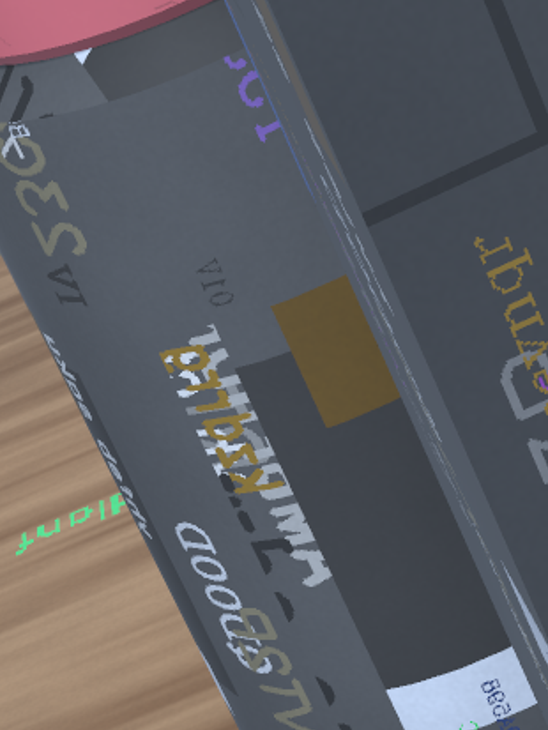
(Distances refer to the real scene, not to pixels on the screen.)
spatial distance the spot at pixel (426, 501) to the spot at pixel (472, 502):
8.3cm
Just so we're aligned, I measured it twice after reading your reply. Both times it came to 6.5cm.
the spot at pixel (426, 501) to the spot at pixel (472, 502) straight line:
6.5cm
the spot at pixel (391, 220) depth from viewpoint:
18.4cm
